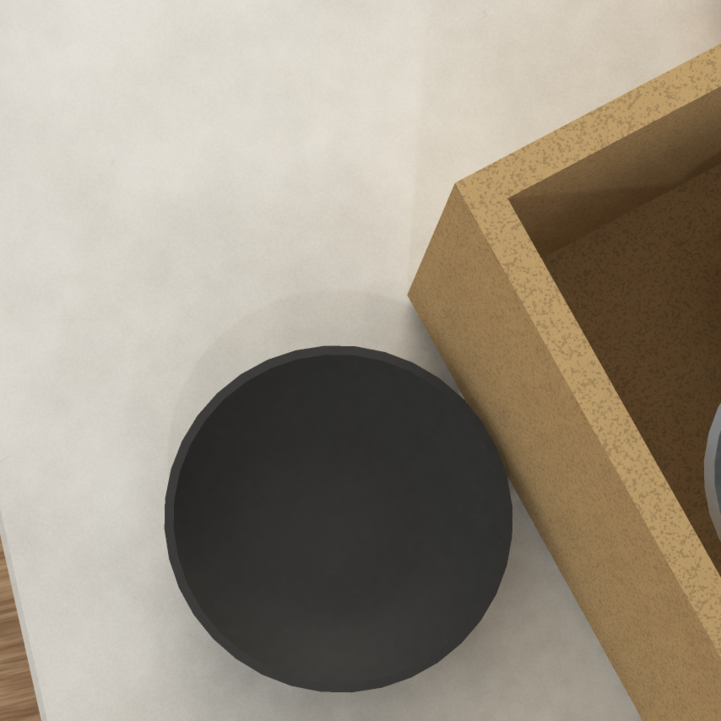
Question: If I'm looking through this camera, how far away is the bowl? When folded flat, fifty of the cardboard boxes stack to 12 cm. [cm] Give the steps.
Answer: Physical span: about 11.2 cm
Edge pixels: (165, 518), (512, 518)
Apparent span = 512 - 165 = 347 px
Focal length: about 2780 px
Distance from the camera = focal length * physical span / apparent span = 2780 * 11.2 / 347 = 89.7 cm
